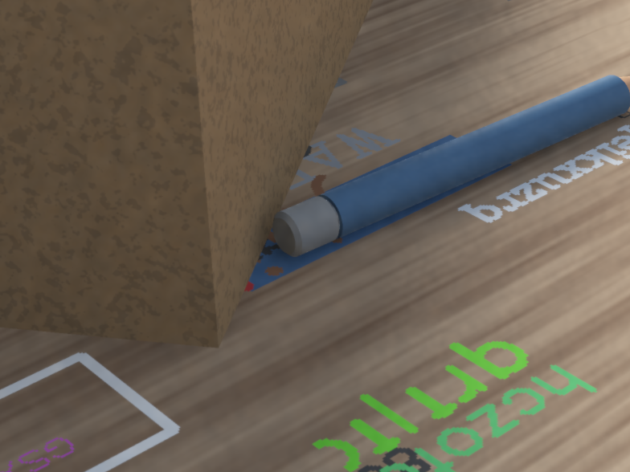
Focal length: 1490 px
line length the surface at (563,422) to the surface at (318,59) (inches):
5
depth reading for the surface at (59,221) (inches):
11
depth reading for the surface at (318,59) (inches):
14
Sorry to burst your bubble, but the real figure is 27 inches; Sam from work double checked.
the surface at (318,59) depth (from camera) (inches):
27
